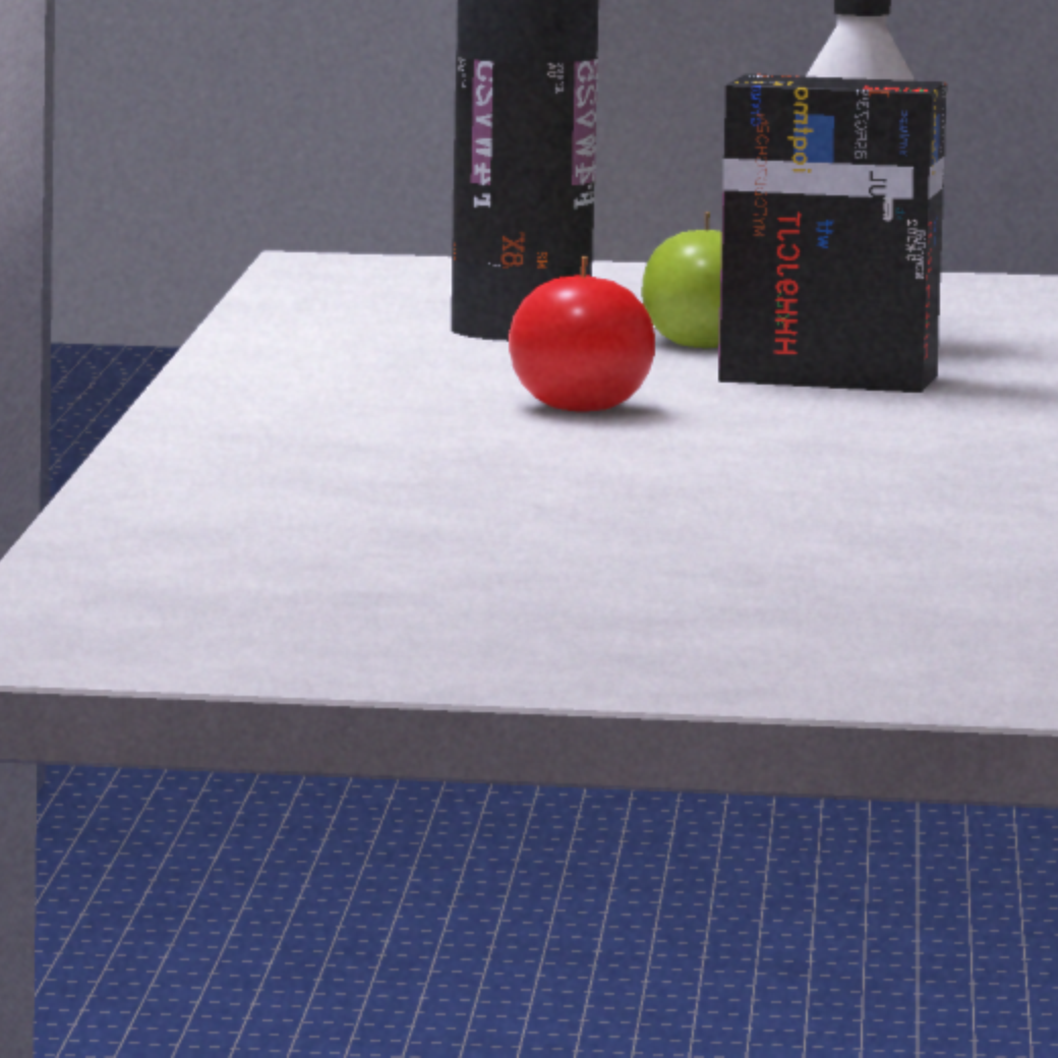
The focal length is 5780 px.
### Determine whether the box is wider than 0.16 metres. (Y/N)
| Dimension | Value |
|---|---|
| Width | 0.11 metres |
N

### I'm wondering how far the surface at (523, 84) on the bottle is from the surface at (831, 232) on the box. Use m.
Straight line: 0.21 metres.

